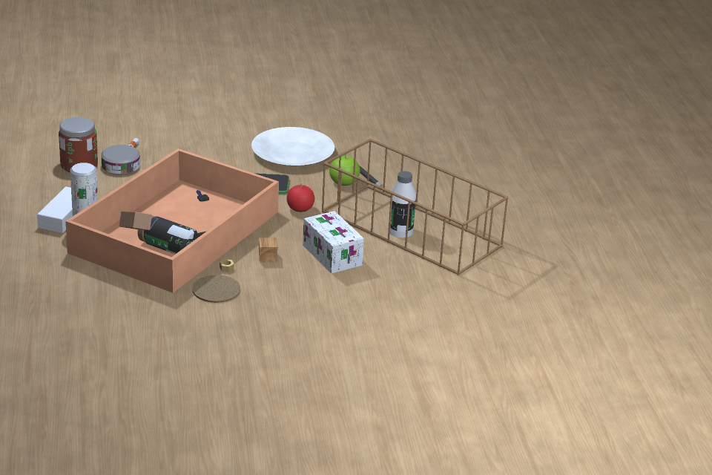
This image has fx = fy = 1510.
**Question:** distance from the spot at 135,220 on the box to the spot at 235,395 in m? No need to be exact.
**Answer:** About 0.5 meters, straight-line.

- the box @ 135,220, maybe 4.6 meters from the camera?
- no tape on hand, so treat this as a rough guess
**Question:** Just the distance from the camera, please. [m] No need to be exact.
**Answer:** I'd estimate 3 meters.

